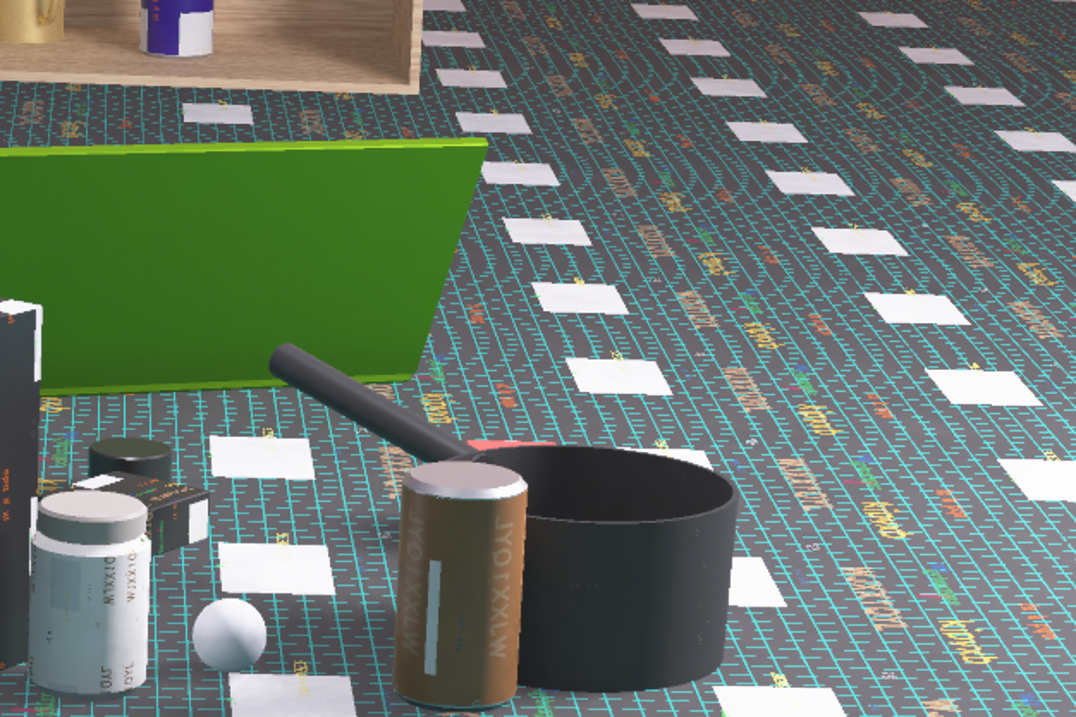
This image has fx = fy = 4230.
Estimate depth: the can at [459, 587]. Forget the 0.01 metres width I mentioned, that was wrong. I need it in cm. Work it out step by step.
Physical size ≈ 6.5 cm
Opposite edges: (398, 584), (522, 590)
Size in pixels = √((522 - 398)² + (590 - 584)²) = 124 px
Depth = focal length · physical size / size in pixels = 4230 · 6.5 / 124 = 221.7 cm
